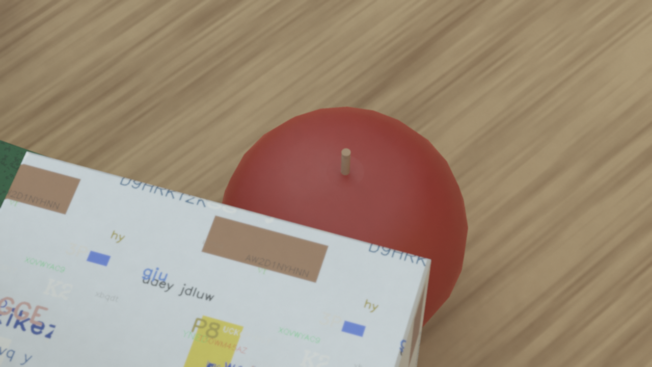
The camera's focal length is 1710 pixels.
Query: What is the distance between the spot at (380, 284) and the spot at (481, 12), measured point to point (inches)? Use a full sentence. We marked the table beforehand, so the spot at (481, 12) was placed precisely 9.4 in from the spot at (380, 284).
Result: The Euclidean distance from the spot at (380, 284) to the spot at (481, 12) measures 9.4 in.
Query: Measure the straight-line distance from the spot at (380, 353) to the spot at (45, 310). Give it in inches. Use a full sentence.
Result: In the real scene, the spot at (380, 353) and the spot at (45, 310) are separated by 2.9 in, point to point.
